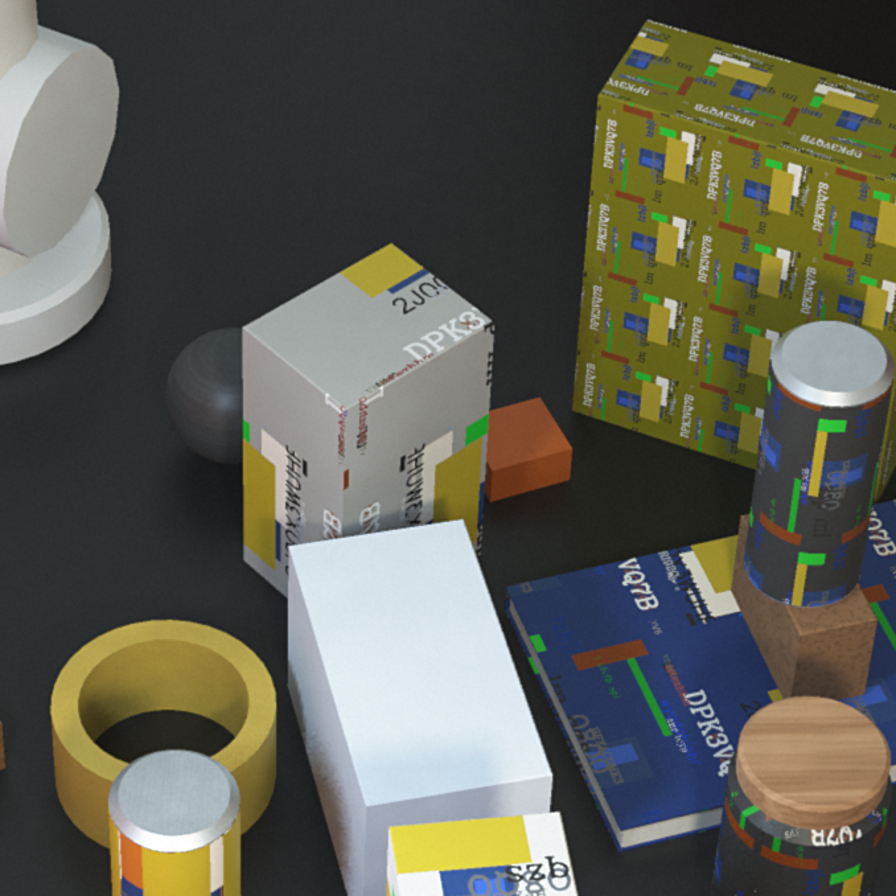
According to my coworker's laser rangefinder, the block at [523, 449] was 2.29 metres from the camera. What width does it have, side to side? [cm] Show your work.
Distance = 229.0 cm (as stated)
Opposite edges: (487, 457), (563, 435)
Size in the image = √((563 − 487)² + (457 − 435)²) = 79 px
Focal length ≈ 3580 px
Actual size = distance × size in the image ÷ focal length = 229.0 × 79 ÷ 3580 = 5.1 cm
